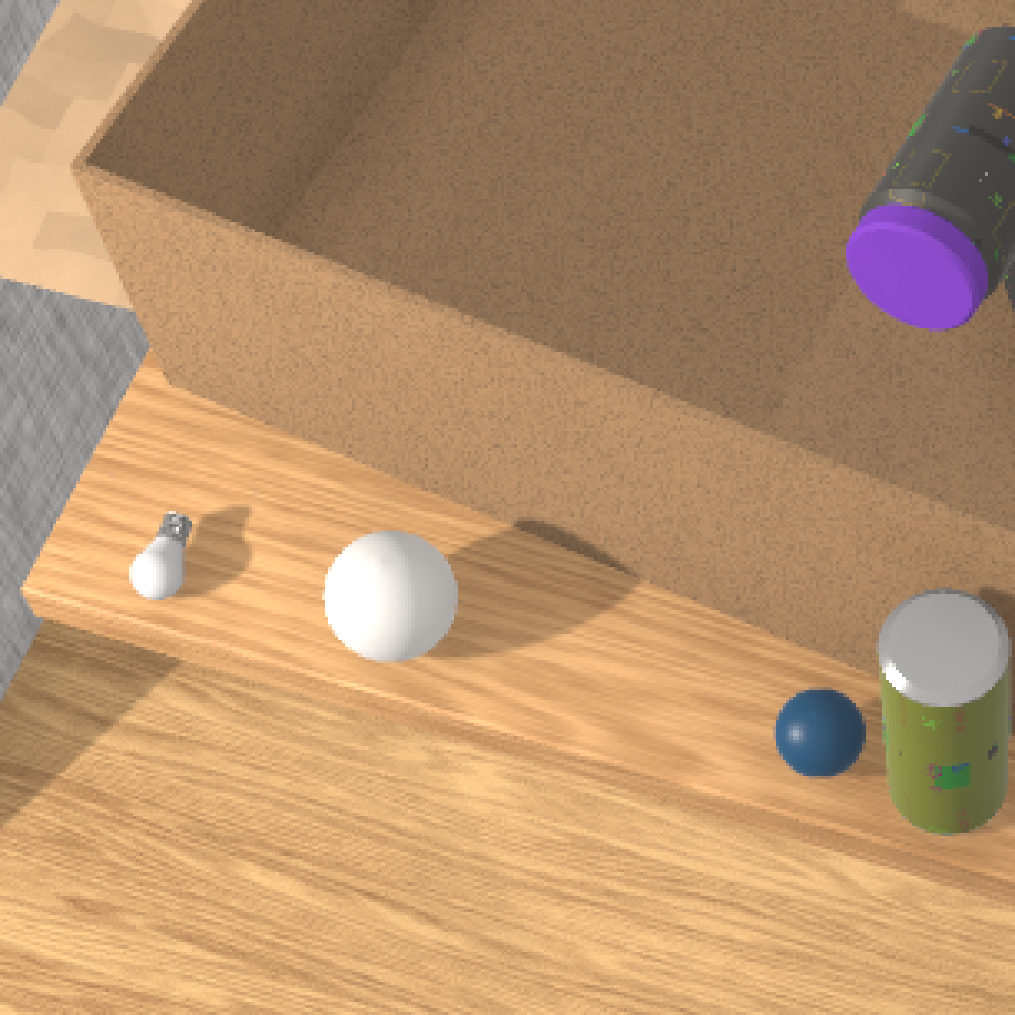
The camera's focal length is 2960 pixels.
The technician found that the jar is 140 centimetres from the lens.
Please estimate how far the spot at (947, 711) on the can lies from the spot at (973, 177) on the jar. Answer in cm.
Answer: 26 centimetres.
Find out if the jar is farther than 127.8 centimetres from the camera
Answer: Yes.
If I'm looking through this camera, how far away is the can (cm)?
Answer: 133.1 centimetres.
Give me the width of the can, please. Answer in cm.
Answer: 5.6 centimetres.
